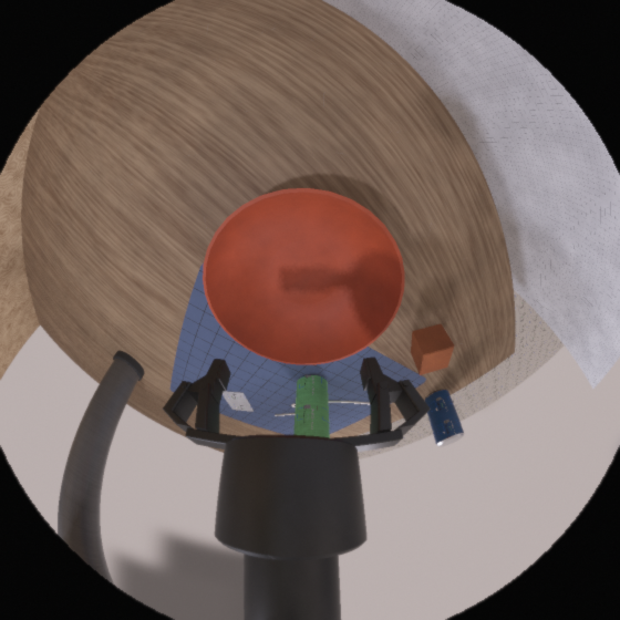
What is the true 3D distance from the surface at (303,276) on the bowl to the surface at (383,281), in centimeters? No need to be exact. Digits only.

9

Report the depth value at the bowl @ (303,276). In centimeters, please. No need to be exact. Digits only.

23

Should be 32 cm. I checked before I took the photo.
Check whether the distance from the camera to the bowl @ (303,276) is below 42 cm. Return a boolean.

True

